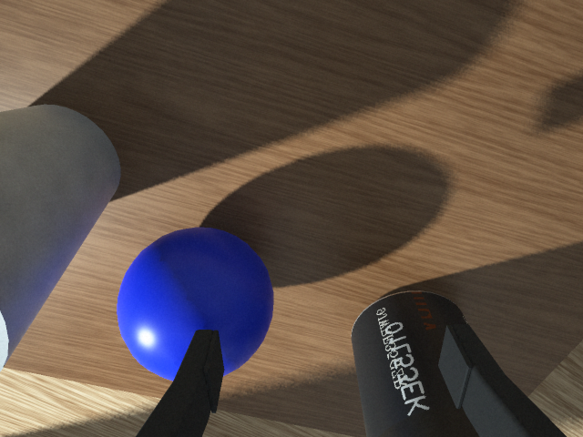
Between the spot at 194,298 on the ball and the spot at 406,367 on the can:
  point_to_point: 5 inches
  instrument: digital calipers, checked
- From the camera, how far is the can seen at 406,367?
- 8.5 inches
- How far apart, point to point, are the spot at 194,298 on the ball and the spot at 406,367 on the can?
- 5 inches
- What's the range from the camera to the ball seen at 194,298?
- 7.2 inches
